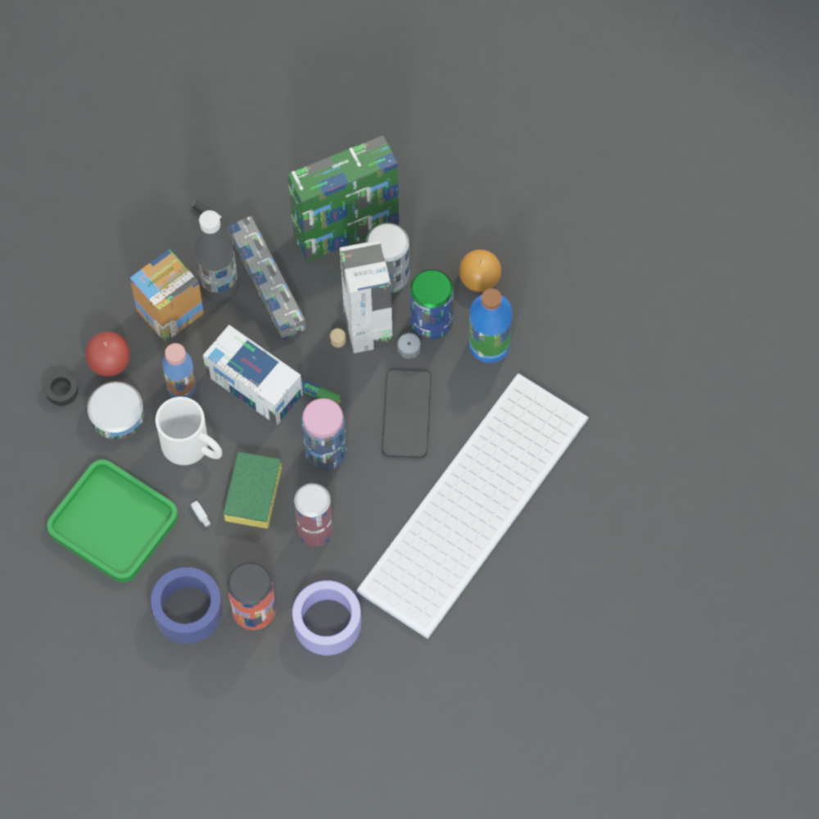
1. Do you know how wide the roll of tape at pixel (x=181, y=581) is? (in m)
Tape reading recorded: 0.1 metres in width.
0.1 metres
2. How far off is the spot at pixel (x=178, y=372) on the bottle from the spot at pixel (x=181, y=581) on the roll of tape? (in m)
0.31 metres
